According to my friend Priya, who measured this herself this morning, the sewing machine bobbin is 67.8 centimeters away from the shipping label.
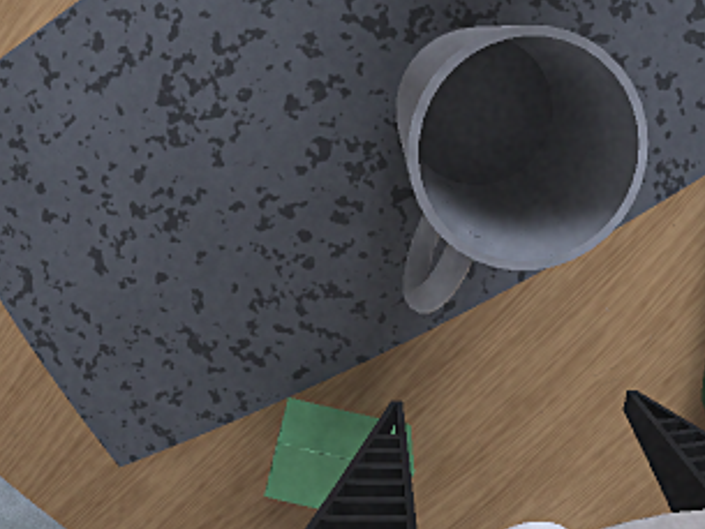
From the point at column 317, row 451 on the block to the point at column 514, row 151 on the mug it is 16.1 centimeters.
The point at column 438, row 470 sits 35.1 centimeters from the camera.
